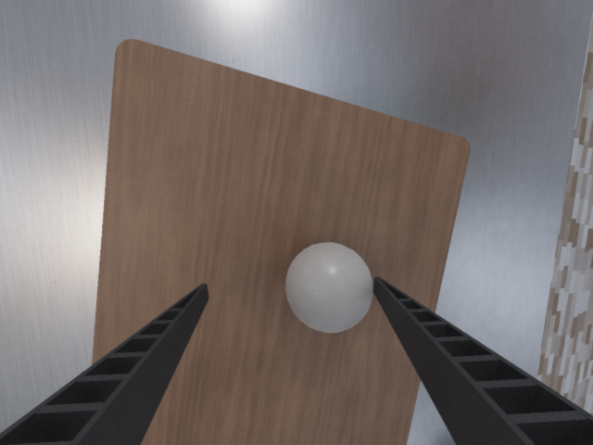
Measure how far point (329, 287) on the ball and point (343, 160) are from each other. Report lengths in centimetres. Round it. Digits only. 10
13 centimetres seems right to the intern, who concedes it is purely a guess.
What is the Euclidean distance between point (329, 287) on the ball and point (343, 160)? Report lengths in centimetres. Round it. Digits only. 10
